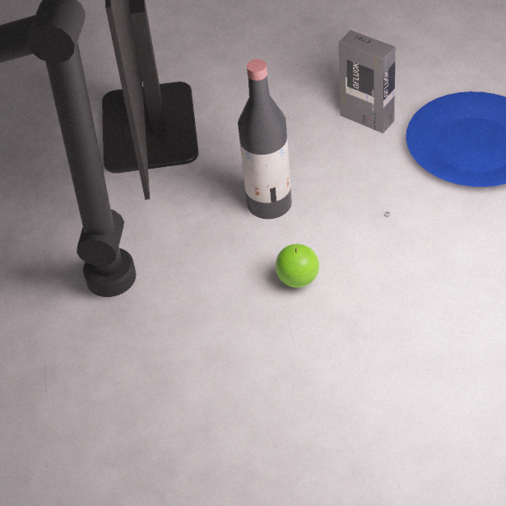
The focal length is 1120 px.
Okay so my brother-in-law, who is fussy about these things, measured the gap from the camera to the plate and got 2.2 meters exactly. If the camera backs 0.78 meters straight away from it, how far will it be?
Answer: That comes to 2.98 meters.
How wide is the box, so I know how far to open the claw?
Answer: 0.11 meters
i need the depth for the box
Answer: Depth: 2.17 meters.
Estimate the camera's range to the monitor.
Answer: Depth: 2.12 meters.
